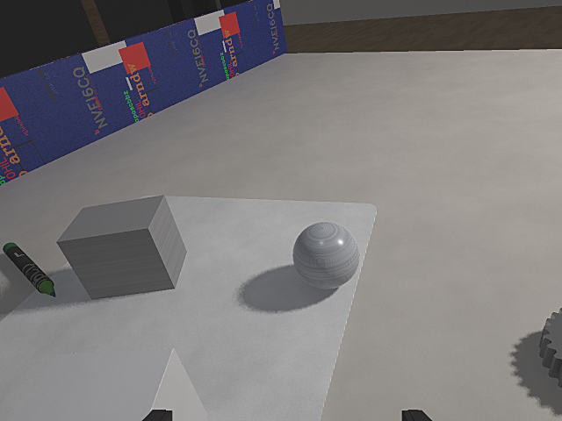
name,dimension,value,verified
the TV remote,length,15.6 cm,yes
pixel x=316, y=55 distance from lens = 93.3 cm.
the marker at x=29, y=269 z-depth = 36.8 cm.
